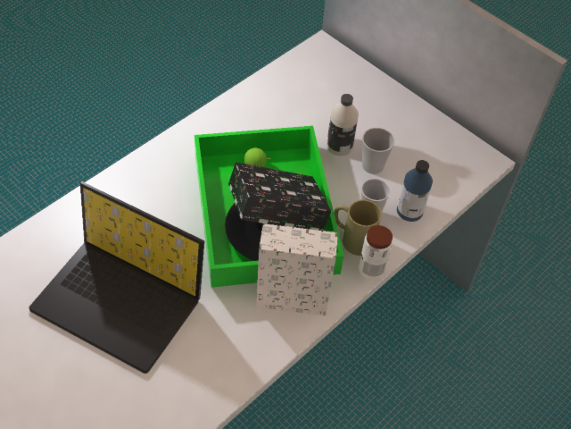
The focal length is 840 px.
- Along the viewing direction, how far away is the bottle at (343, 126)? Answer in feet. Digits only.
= 6.8
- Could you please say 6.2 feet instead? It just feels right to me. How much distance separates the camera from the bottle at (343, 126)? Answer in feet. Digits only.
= 6.8
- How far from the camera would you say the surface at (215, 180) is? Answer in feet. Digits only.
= 6.9
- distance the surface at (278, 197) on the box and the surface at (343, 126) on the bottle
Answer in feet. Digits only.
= 1
